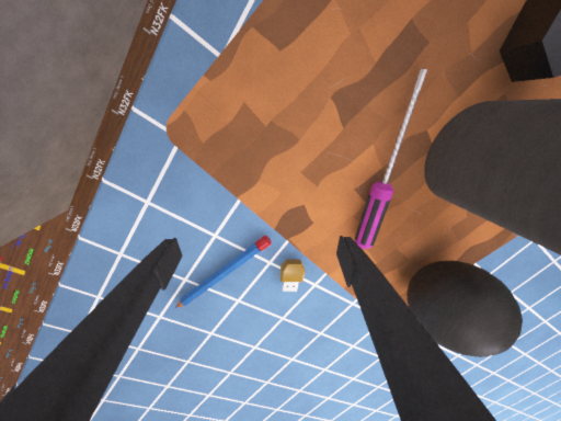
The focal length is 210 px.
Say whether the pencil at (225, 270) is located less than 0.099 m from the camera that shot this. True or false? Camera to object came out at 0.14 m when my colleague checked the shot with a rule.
false
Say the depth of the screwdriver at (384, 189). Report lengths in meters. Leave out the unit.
0.121
